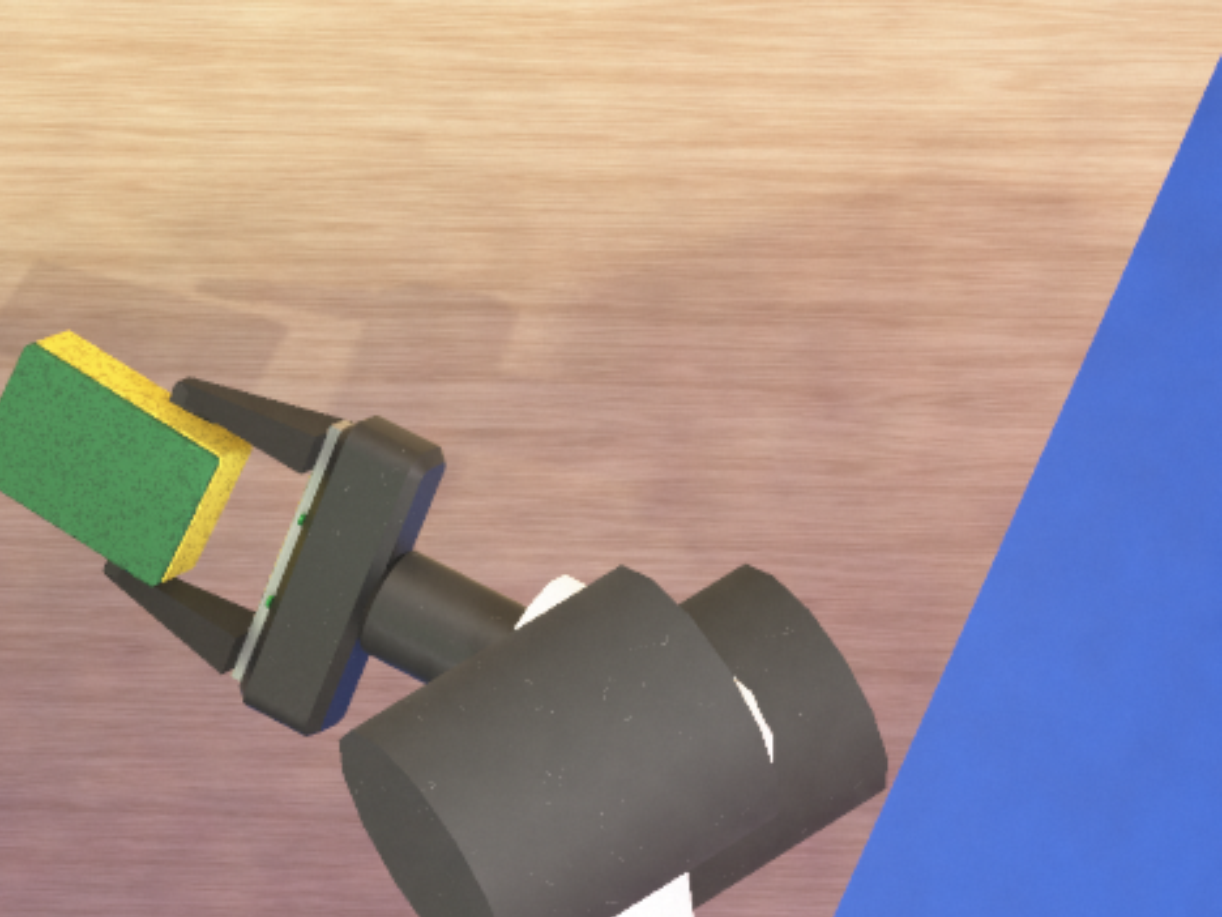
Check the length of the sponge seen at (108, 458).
Approx. 9 cm.
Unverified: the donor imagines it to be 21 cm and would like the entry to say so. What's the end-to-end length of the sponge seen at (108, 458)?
Approx. 9 cm.
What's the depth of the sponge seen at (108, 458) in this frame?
Approx. 205 cm.
